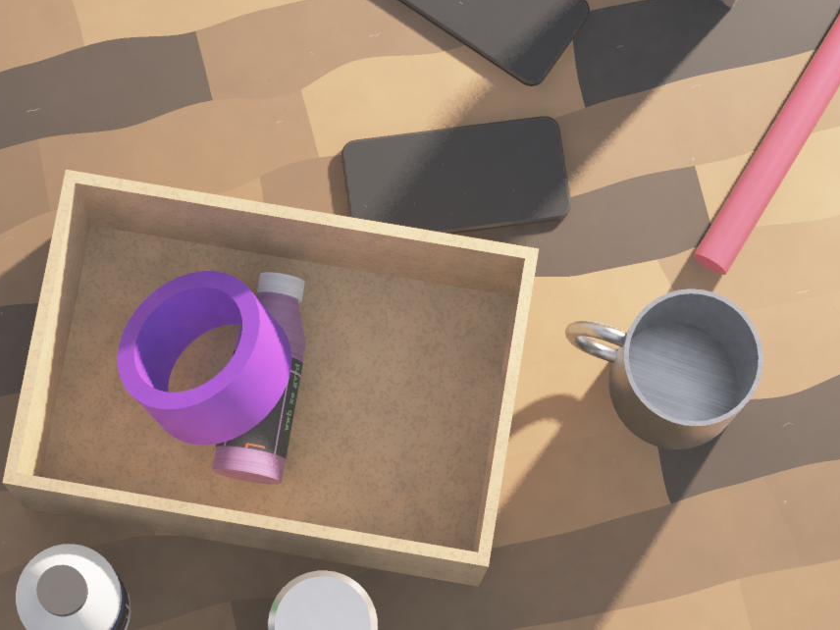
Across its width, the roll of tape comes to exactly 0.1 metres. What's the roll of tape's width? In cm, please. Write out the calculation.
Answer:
Physical size = 10.0 cm (as stated)
Answer: 10.0 cm
